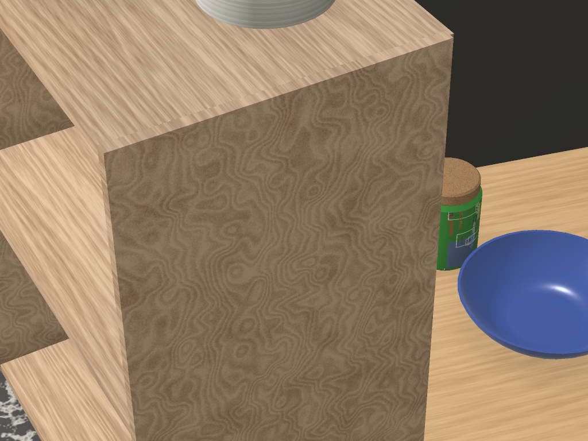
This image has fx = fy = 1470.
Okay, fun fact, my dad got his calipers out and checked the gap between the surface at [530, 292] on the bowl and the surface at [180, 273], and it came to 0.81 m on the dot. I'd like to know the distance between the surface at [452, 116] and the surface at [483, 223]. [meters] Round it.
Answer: 0.39 m
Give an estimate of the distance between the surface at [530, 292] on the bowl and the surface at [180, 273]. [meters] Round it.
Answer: 0.81 m
